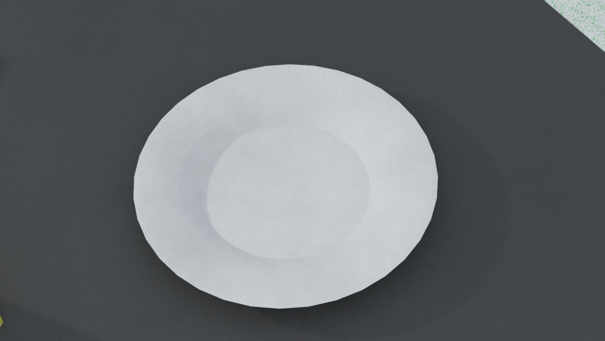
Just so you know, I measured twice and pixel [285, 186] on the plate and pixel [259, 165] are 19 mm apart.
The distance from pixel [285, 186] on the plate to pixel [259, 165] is 19 mm.
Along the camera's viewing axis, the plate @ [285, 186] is 573 mm out.
